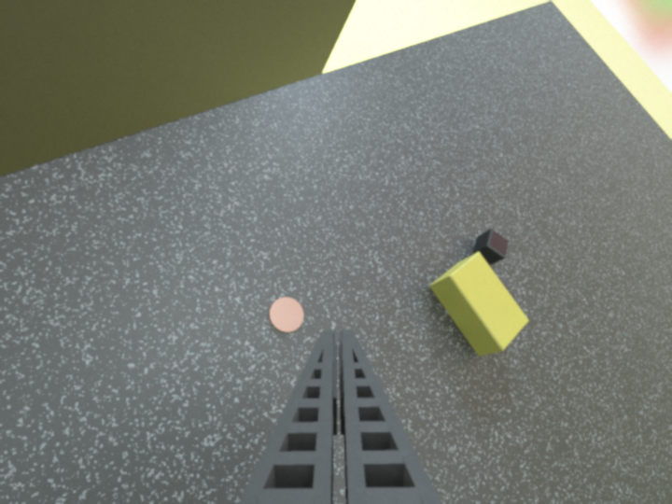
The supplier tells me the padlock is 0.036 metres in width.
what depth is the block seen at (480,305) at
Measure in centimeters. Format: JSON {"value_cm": 28.3}
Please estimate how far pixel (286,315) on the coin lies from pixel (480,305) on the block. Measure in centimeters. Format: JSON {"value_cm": 14.5}
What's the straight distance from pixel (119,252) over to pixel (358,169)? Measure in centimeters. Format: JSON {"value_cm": 19.1}
